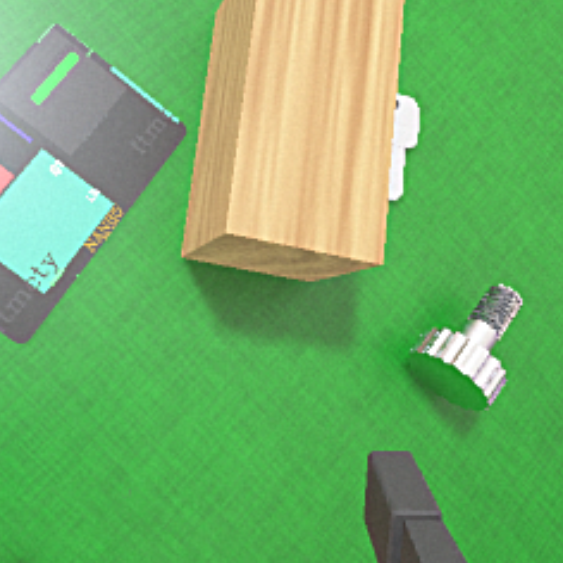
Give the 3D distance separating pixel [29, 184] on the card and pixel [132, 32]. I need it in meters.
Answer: 0.06 metres
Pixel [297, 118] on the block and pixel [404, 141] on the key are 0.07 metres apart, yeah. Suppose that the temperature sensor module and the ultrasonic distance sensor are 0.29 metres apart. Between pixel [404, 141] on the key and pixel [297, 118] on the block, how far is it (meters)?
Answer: 0.07 metres
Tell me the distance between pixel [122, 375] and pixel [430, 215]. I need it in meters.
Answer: 0.12 metres
